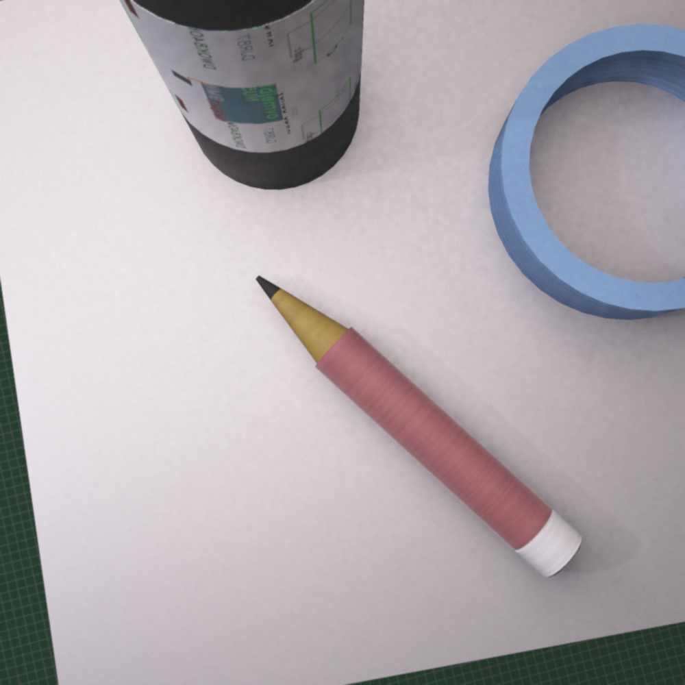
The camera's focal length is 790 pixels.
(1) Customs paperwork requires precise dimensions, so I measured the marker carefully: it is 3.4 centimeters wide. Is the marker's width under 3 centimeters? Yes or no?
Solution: No
